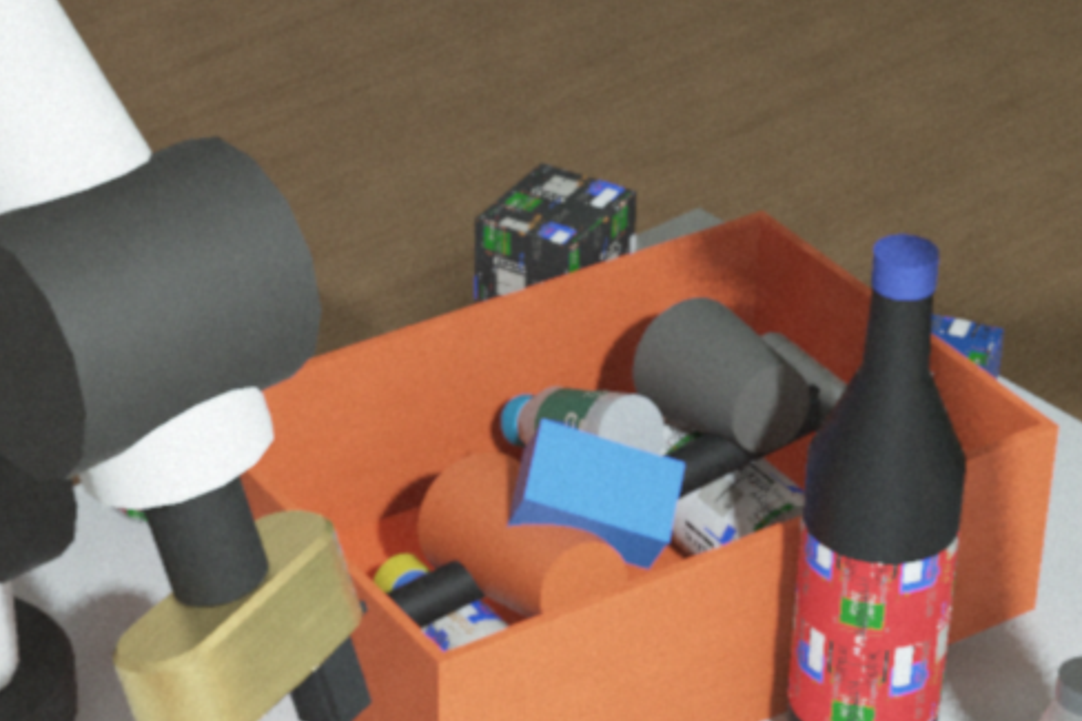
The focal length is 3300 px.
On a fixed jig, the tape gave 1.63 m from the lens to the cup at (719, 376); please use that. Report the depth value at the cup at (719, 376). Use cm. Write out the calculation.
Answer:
Depth ≈ 163.0 cm (as stated)
So the depth is 163.0 cm.
